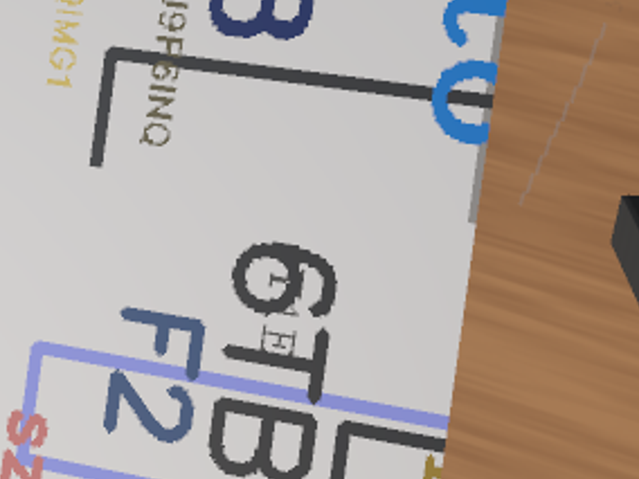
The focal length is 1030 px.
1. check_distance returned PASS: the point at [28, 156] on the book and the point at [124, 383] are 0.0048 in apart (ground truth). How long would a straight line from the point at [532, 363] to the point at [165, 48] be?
2.4 in
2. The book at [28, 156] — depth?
4.8 in
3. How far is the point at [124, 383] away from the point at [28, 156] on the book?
0.0048 in can't be right. It looks like about 1.2 in.
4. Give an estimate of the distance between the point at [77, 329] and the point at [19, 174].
0.8 in
